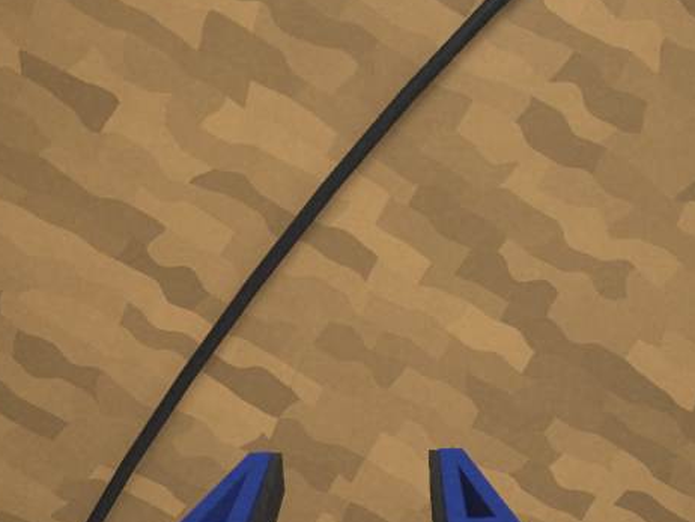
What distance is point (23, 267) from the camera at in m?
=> 0.211 meters.
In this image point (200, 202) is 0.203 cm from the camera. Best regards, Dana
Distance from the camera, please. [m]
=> It looks closer to 0.203 meters, so I'd double-check that 0.203 cm.
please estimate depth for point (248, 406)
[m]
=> 0.219 meters.
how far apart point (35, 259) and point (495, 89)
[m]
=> 0.15 meters.
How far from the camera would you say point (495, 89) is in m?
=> 0.19 meters.
